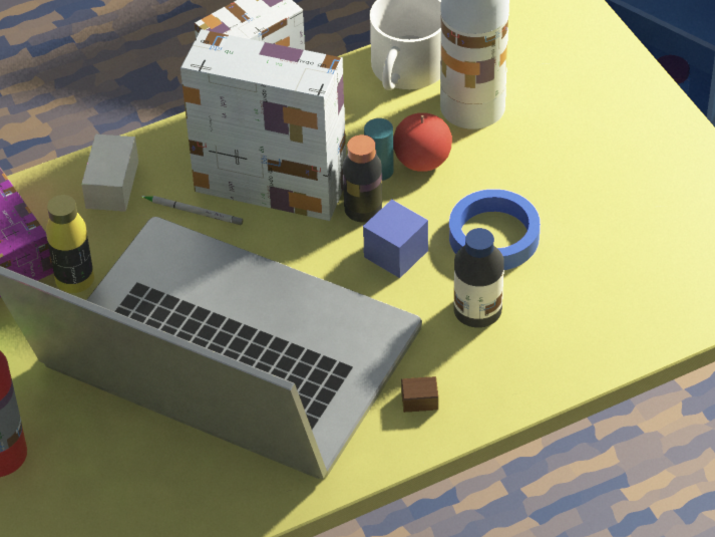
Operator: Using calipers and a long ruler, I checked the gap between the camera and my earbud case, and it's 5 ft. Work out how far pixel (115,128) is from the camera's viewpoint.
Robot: approx. 12.7 ft
